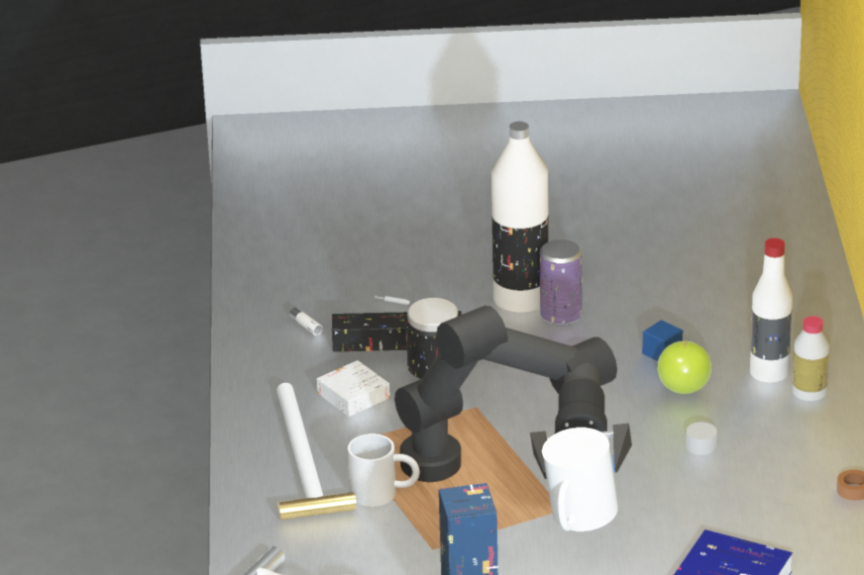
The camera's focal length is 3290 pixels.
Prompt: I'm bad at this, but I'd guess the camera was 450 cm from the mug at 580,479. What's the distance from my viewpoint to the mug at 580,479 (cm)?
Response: 442

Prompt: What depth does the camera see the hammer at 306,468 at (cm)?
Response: 481

